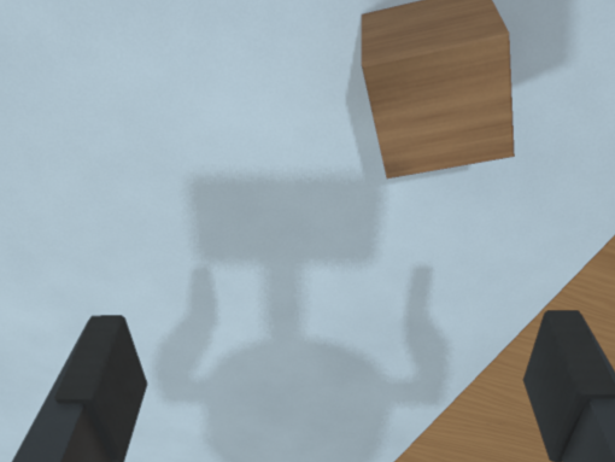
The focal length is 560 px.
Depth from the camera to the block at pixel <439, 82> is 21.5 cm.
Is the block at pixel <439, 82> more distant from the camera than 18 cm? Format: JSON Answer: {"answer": true}
